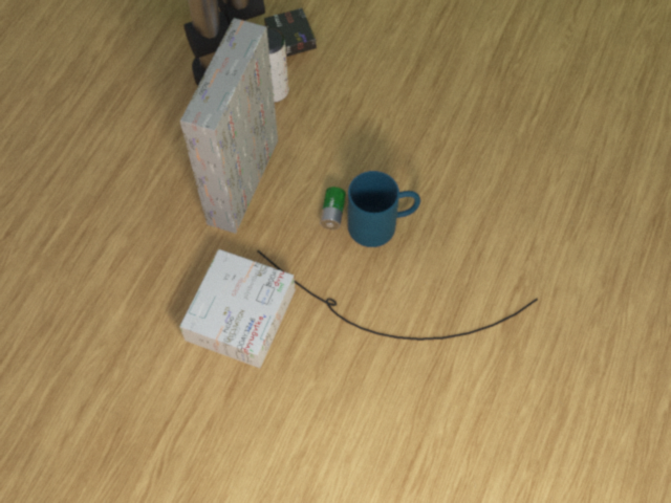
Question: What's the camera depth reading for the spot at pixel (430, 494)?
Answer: 1.25 m

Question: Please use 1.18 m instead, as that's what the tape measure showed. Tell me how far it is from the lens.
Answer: 1.18 m

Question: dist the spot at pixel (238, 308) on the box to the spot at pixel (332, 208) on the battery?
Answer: 0.22 m

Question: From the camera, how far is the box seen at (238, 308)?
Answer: 1.25 m

